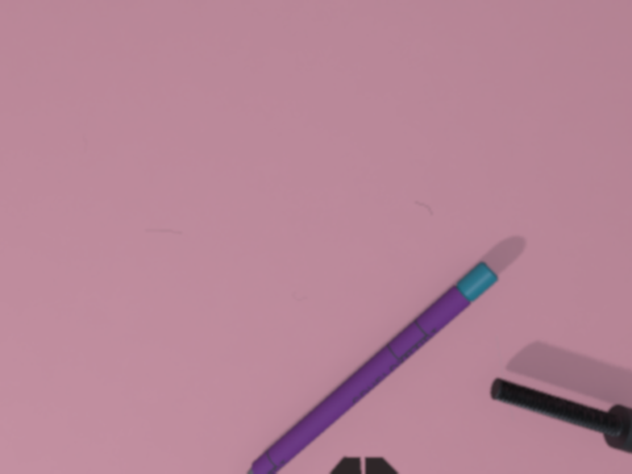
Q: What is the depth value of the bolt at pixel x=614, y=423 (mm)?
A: Roughly 169 mm
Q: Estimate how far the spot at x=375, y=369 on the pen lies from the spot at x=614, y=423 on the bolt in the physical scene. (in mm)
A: Roughly 84 mm
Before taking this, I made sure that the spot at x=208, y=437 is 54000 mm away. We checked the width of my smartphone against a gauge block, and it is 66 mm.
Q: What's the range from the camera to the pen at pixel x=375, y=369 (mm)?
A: Roughly 174 mm
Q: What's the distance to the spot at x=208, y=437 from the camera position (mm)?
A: 54000 mm can't be right. It looks like about 194 mm.
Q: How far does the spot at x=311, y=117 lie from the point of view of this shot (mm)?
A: Roughly 166 mm
